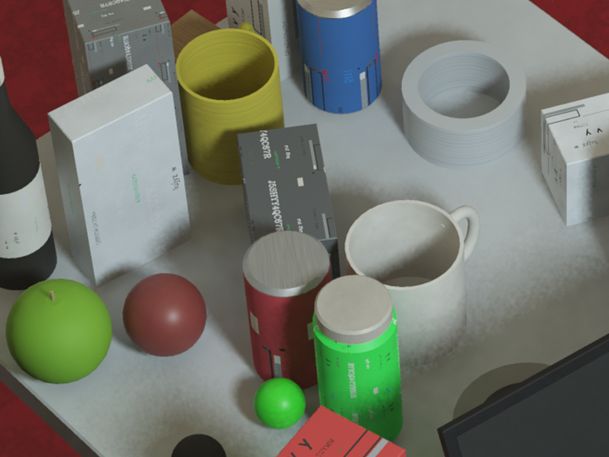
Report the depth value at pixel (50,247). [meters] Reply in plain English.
Roughly 2.63 m.

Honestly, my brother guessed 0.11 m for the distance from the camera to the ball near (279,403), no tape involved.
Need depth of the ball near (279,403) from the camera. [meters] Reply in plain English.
I'd say 2.5 m.

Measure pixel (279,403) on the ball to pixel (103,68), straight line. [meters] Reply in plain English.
Somewhere around 0.31 m.

